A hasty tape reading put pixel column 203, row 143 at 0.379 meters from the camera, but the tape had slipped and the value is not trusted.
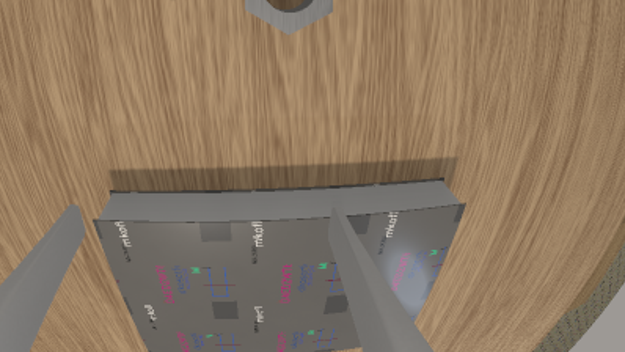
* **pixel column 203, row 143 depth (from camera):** 0.179 meters
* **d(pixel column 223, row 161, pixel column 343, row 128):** 0.07 meters
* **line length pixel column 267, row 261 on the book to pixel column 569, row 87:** 0.255 meters
